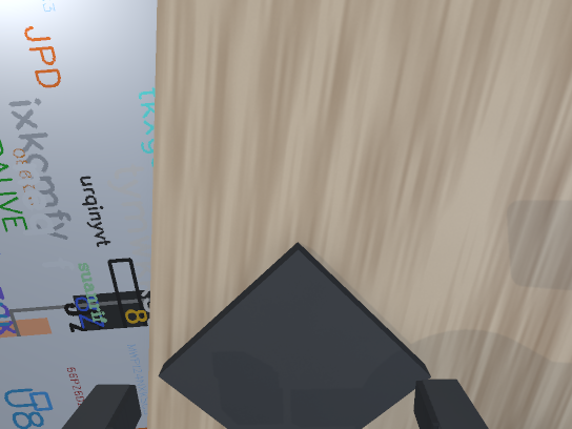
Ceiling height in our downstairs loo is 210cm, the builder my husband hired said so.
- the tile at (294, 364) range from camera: 15.8cm
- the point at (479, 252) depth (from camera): 15.2cm
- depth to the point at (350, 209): 14.8cm
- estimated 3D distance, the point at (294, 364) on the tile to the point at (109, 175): 9.8cm
